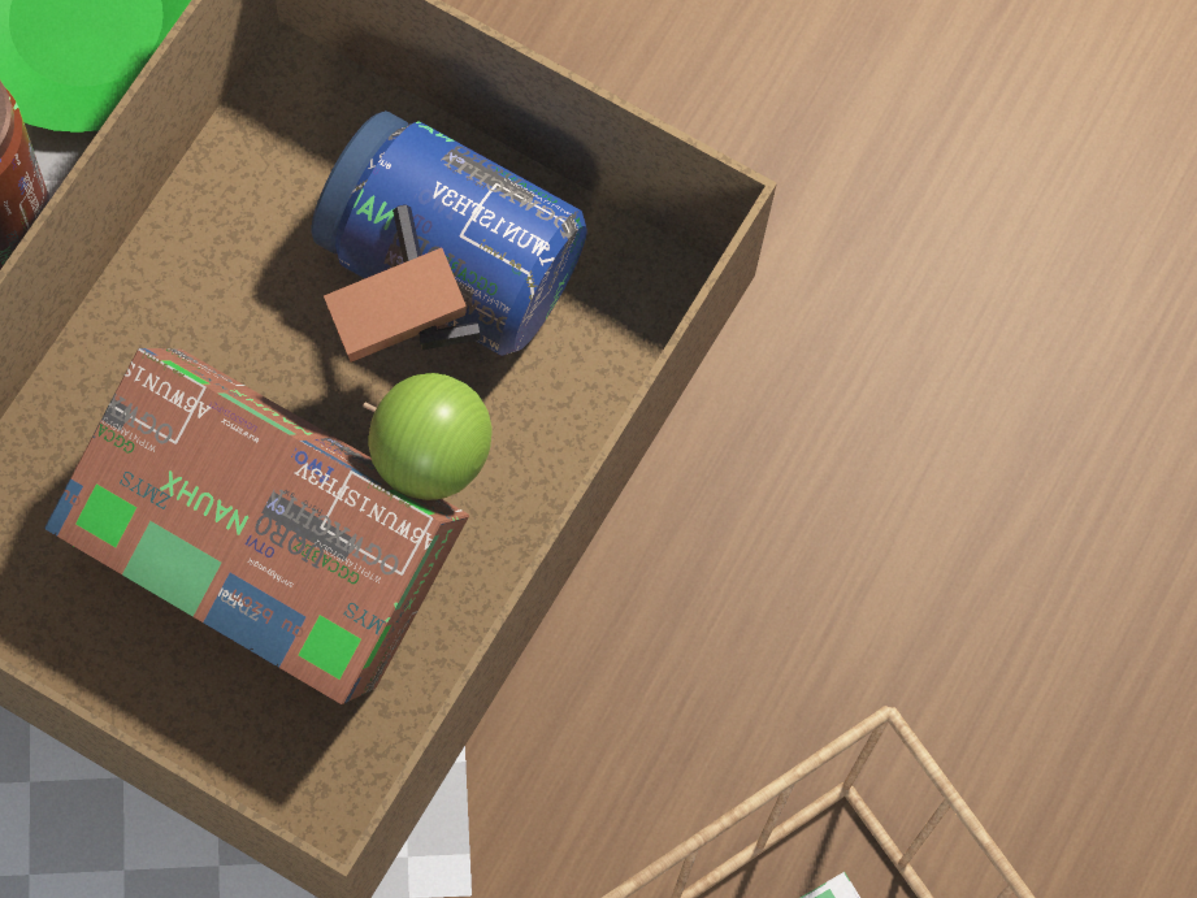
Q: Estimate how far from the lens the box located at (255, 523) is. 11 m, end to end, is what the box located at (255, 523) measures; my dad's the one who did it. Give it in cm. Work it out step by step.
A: 11 m can't be right, so I'll go by the picture.
Actual span ~ 18.0 cm
Edge pixels: (95, 431), (415, 615)
Span in the image = sqrt((415 - 95)**2 + (615 - 431)**2) = 369 px
Focal length ~ 2880 px
Distance from the camera = focal length * actual span / span in the image = 2880 * 18.0 / 369 = 140.5 cm
